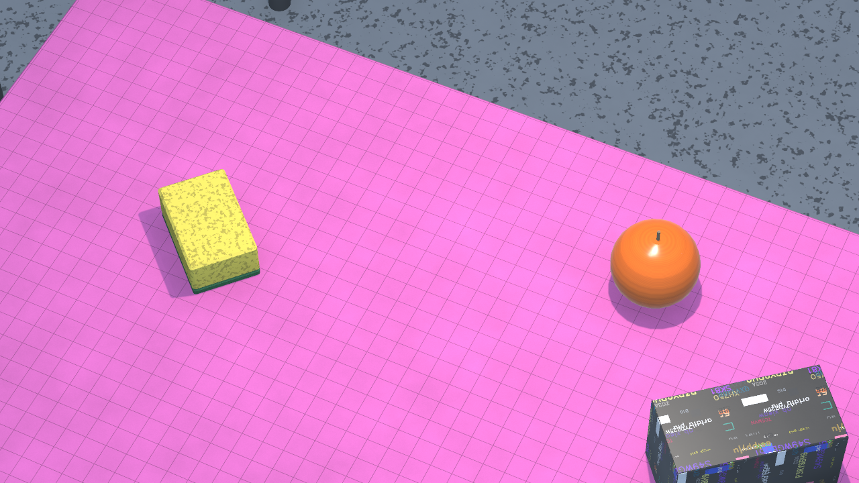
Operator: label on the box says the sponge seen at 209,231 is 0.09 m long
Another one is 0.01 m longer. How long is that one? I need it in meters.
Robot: 0.1 m
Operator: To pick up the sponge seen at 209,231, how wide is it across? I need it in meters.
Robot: 0.06 m
